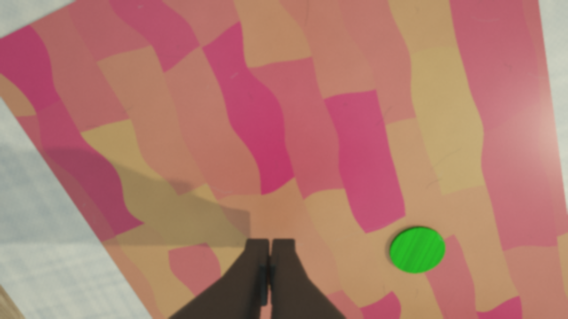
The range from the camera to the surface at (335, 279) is 17 cm.
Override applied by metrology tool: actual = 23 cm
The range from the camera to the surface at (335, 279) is 23 cm.
